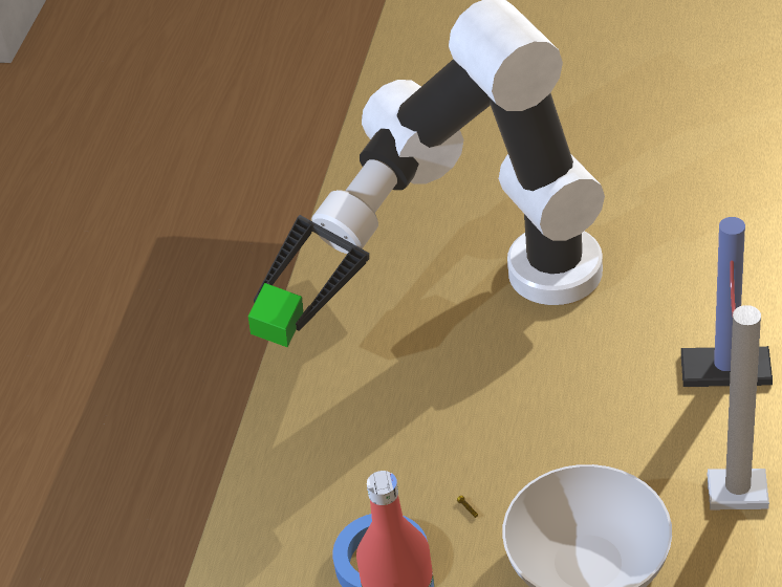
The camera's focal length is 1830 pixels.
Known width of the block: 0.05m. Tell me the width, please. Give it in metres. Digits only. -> 0.05
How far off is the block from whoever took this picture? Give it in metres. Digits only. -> 1.97
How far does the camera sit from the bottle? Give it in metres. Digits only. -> 1.66
